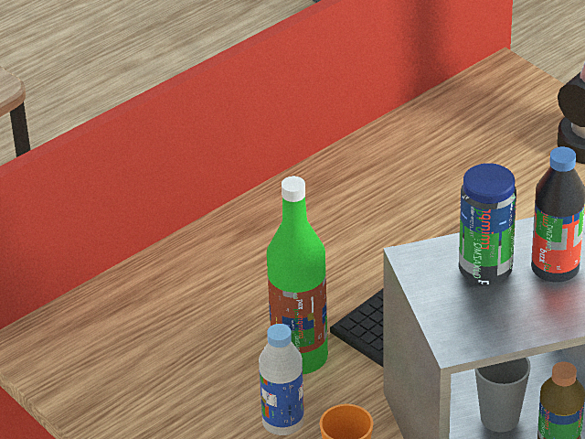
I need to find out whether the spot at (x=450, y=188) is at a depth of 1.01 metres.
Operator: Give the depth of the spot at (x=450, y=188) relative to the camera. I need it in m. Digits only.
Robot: 3.11
